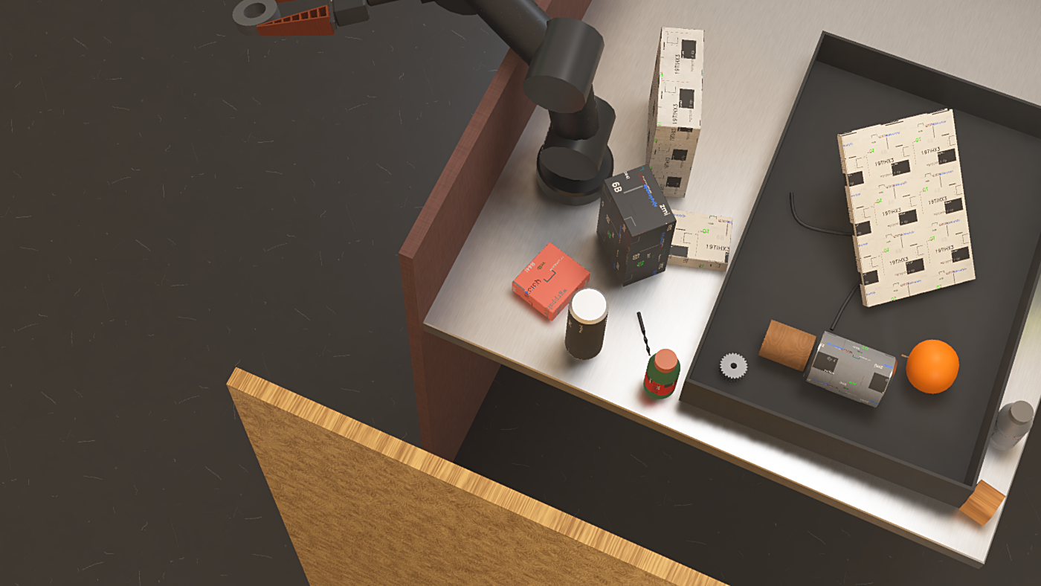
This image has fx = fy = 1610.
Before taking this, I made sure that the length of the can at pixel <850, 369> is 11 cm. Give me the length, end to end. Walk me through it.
Real size: about 11.0 cm (your figure)
Answer: 11.0 cm
